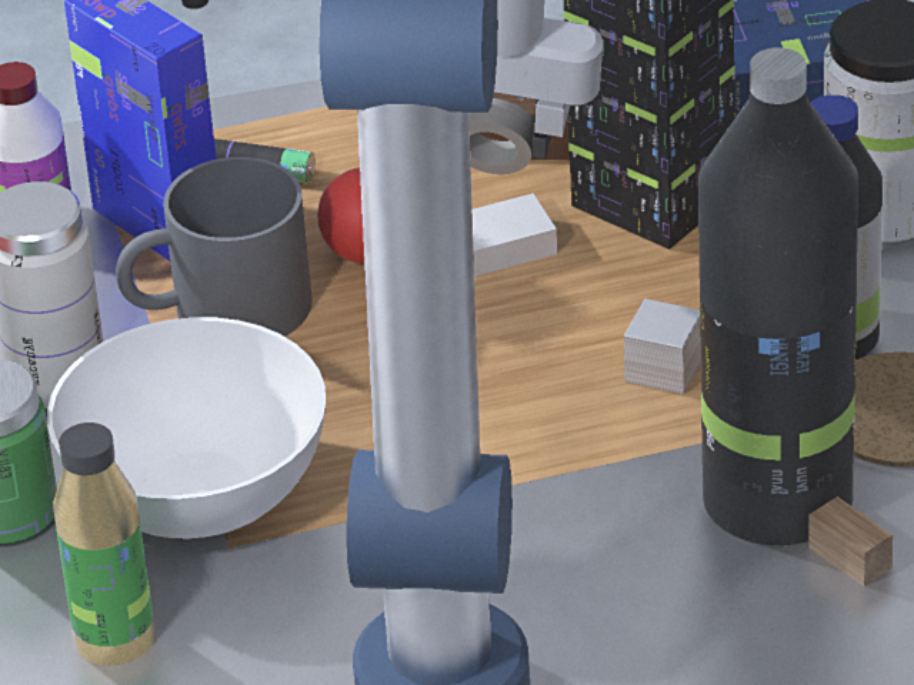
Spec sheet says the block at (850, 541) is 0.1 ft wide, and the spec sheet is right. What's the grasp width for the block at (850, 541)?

0.1 ft.

